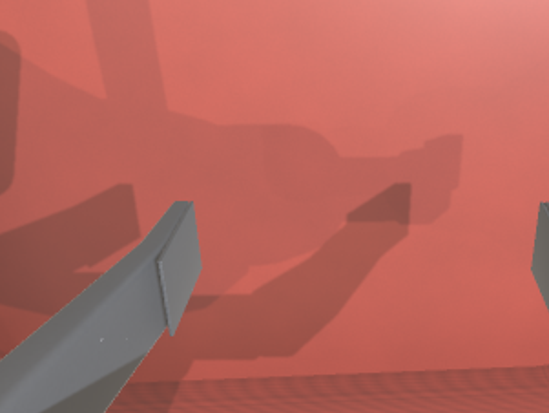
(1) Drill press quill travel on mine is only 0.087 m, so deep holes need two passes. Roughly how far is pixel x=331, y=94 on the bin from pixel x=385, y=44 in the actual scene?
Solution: 0.021 m
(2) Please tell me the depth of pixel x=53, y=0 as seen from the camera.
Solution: 0.175 m
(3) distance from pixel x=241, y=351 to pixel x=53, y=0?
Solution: 0.132 m
